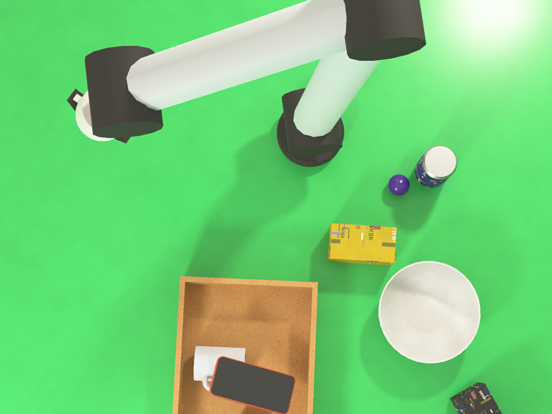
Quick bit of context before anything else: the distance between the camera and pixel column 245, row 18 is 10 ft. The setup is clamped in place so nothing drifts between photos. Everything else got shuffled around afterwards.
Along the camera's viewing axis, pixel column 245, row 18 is 10 ft out.
